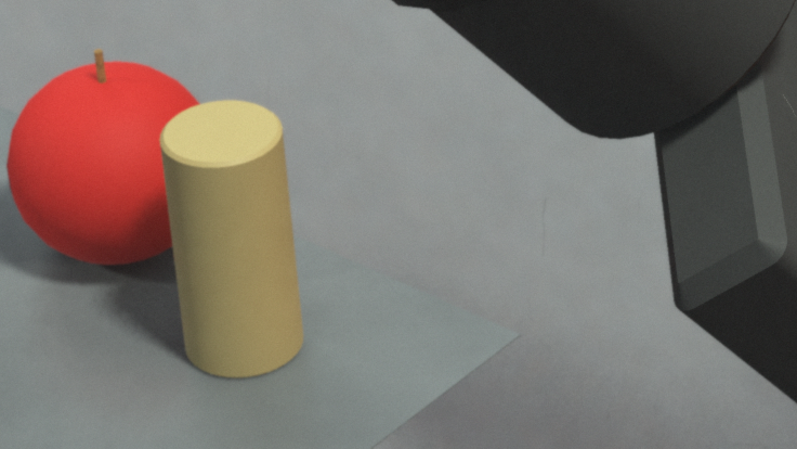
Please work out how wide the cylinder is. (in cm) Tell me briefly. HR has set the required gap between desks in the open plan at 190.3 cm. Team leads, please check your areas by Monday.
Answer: That'd be about 3.3 cm.
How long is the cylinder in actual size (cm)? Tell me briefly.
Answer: Estimated 7.9 cm.
